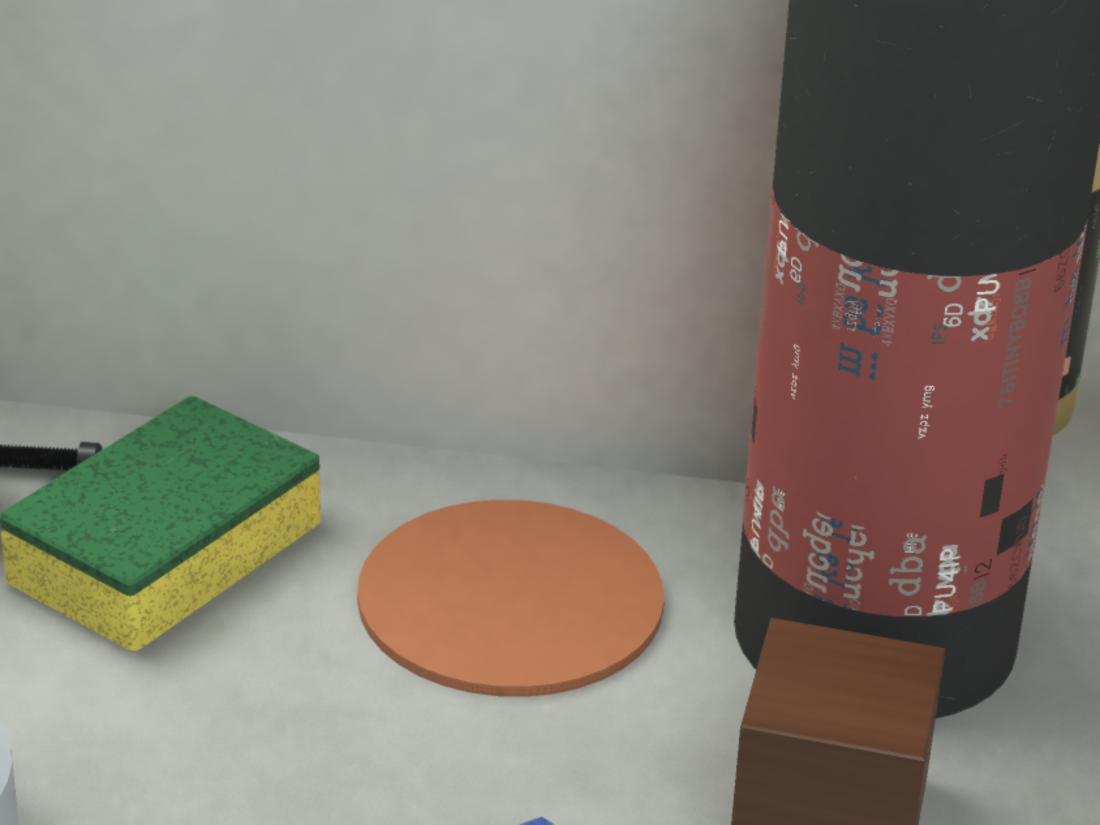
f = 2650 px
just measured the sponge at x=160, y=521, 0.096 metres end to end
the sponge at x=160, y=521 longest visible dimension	0.096 metres
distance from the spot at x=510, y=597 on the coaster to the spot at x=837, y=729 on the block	0.15 metres
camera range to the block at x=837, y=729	0.71 metres
